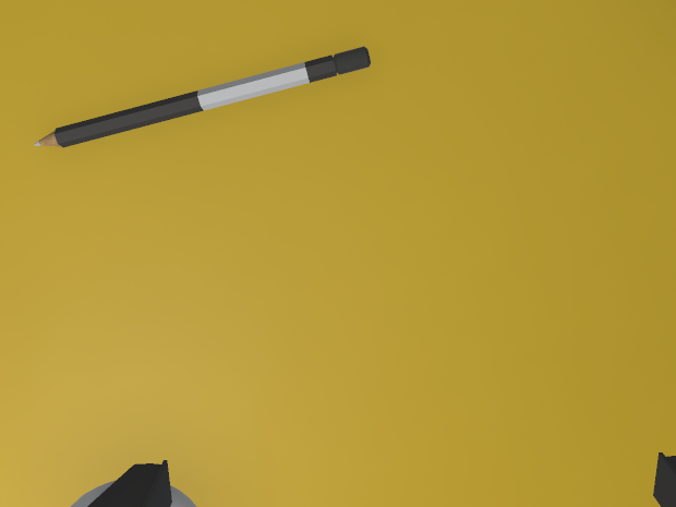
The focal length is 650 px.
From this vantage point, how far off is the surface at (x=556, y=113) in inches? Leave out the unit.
9.5
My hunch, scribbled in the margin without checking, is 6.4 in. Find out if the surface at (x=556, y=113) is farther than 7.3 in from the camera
Yes.
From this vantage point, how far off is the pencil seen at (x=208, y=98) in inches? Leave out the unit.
9.2
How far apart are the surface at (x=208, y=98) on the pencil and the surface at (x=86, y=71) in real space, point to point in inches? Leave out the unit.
1.8
